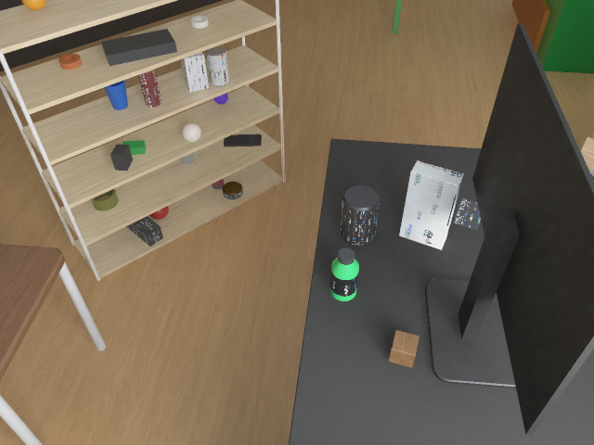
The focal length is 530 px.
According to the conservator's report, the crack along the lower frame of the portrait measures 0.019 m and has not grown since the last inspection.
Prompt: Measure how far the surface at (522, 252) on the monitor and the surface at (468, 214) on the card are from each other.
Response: 0.449 m

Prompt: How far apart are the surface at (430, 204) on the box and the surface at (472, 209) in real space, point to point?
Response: 0.198 m

